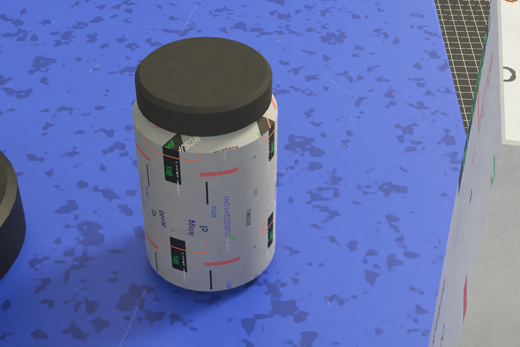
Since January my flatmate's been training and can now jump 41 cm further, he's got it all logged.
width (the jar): 6.1 cm
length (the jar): 11.7 cm
